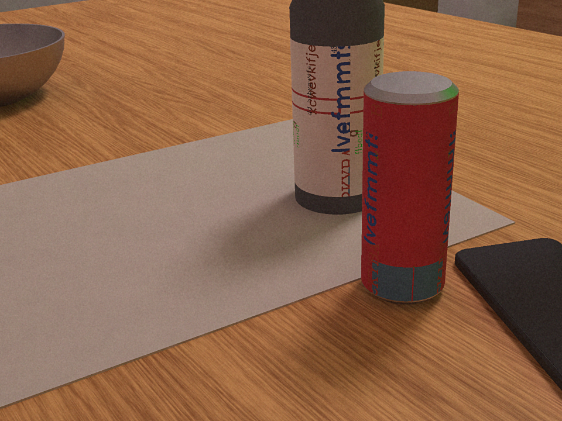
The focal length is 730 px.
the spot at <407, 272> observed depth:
433 mm
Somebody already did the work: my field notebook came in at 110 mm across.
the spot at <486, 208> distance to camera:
562 mm
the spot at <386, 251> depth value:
431 mm
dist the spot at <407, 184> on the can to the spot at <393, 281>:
65 mm
